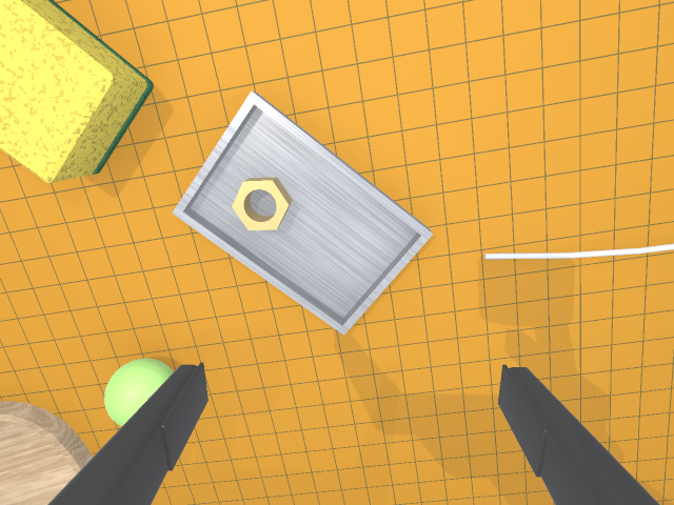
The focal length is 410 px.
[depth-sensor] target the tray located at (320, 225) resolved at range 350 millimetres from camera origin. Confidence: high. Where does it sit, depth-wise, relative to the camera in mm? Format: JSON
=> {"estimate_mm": 350}
